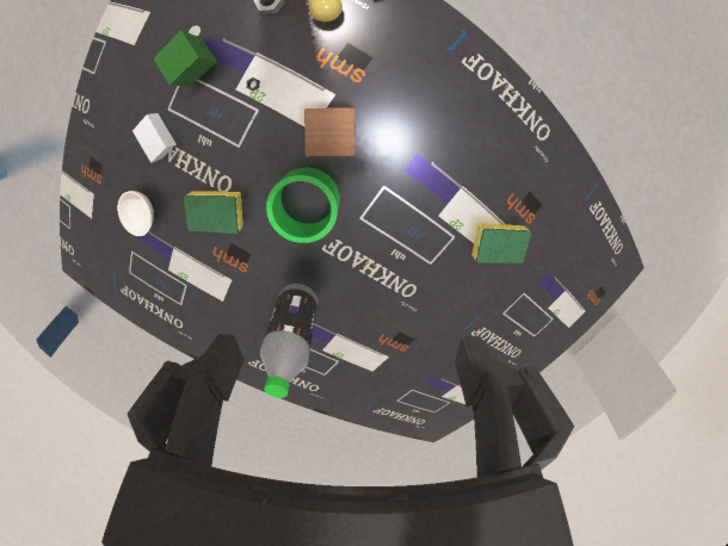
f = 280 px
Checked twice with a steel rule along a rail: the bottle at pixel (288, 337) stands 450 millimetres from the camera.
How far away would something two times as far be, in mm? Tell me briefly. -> That would be 900 millimetres.
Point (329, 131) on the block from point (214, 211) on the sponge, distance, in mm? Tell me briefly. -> It comes to 256 millimetres.
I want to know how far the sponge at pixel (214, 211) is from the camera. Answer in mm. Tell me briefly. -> 455 millimetres from the camera.
